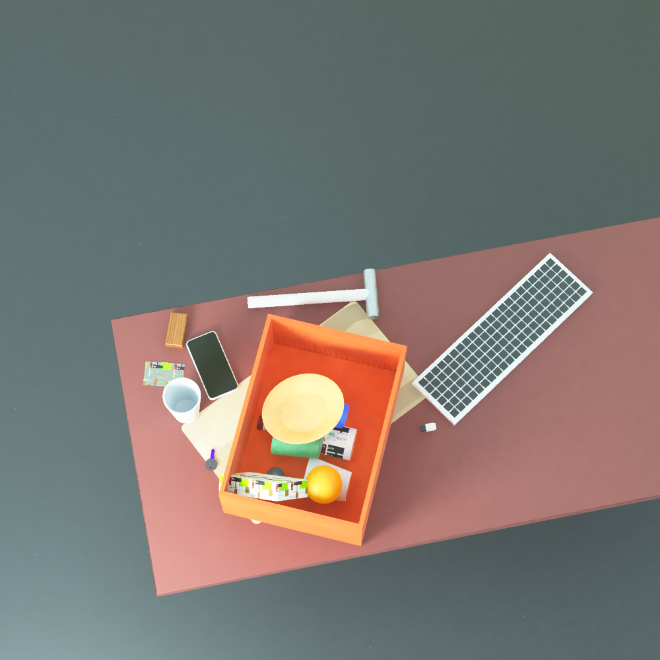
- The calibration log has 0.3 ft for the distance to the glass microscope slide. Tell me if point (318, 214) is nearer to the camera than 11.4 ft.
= no
